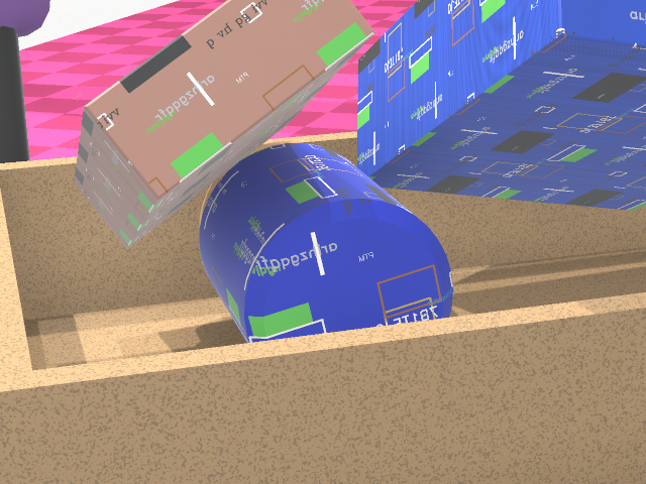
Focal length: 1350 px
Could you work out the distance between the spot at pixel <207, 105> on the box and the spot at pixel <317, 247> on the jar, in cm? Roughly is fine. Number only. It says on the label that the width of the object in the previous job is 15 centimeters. 10
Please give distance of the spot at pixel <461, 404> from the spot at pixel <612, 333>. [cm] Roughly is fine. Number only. 5
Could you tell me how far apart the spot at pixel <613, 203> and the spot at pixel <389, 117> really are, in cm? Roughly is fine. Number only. 13
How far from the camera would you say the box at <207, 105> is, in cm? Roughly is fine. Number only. 42
